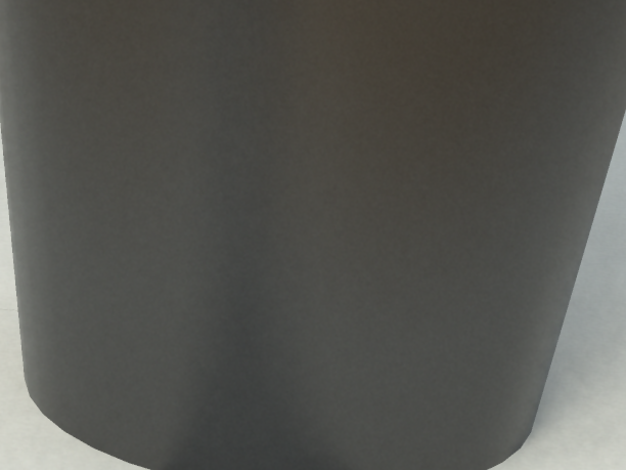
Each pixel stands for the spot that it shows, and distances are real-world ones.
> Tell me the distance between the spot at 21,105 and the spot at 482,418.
0.057 metres
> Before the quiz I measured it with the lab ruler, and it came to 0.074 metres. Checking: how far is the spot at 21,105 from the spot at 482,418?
0.074 metres
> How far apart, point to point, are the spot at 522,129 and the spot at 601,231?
0.136 metres
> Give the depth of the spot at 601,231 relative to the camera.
0.467 metres
